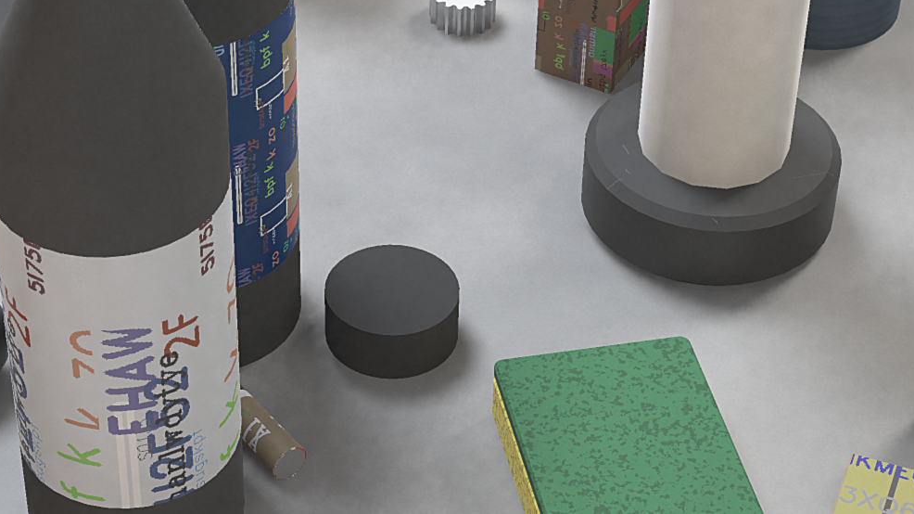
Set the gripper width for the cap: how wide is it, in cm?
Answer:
4.9
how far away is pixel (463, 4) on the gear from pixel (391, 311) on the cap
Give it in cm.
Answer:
20.8
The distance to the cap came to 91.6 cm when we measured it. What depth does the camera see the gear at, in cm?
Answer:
108
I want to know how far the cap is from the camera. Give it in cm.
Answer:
91.6
